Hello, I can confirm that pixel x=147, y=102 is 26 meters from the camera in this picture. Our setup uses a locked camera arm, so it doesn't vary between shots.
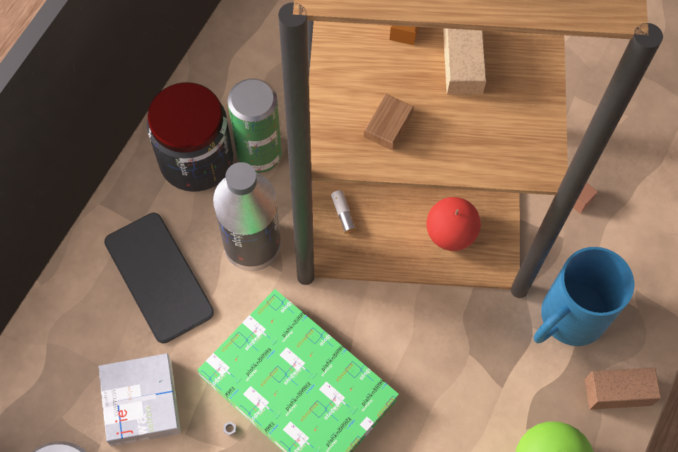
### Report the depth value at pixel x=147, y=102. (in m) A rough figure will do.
About 1.45 meters, going by the photo. Is 26 meters a typo?

